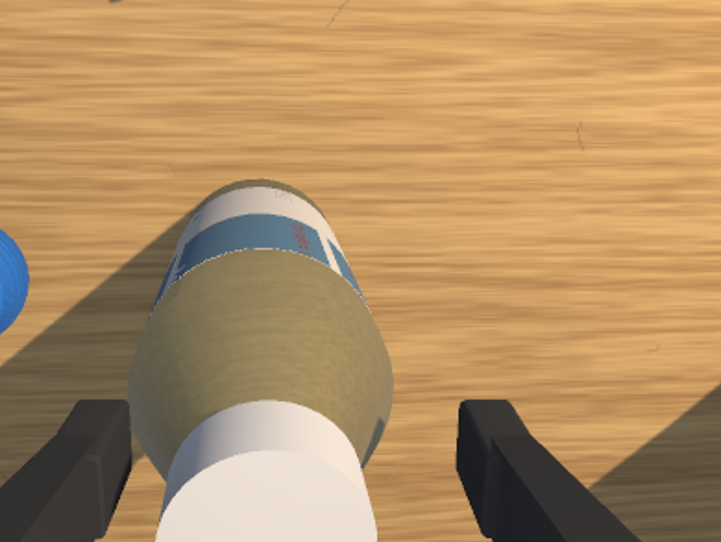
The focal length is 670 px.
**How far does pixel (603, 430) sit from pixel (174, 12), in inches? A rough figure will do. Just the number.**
8

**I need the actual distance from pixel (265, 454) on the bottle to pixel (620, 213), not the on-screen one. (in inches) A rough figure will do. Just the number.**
7

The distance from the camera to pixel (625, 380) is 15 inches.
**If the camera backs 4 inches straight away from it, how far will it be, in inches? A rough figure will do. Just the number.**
19

